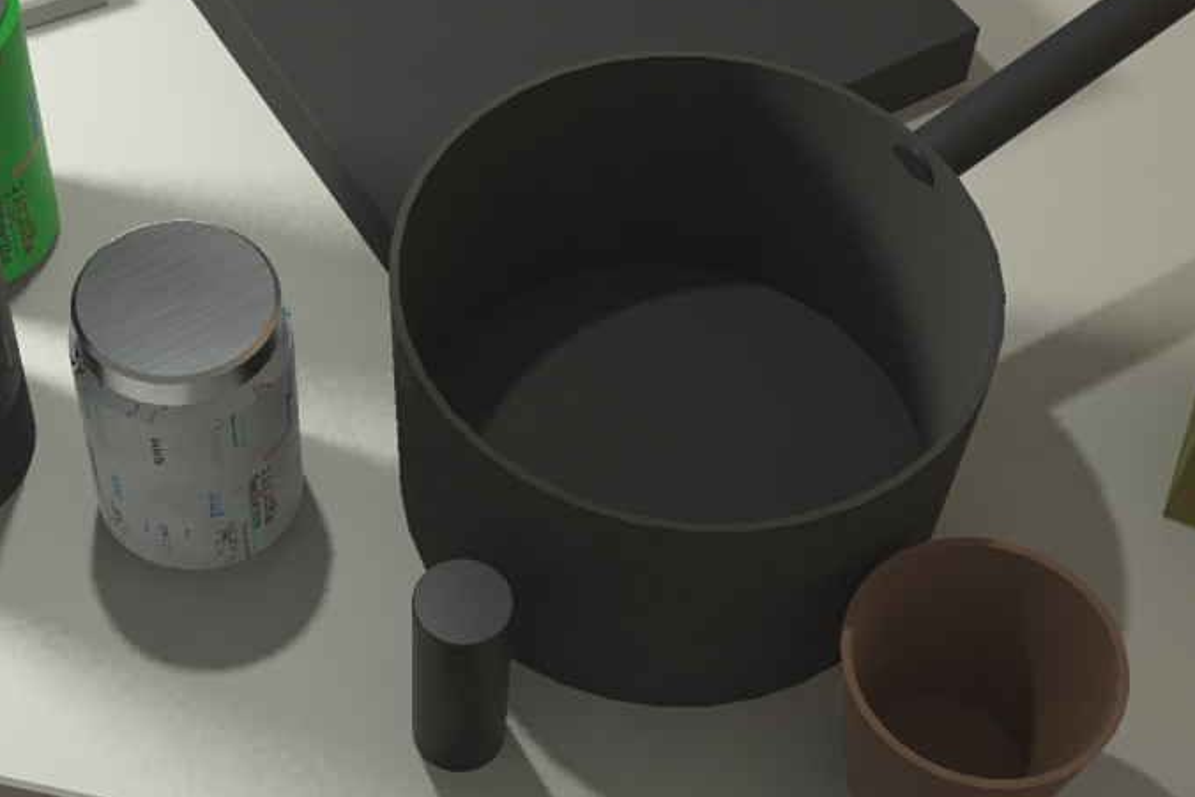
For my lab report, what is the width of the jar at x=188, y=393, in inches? 2.8 in.
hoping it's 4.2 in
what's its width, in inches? 2.8 in.
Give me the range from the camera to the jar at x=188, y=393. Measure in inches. 29.2 in.
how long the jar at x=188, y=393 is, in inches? 4.9 in.
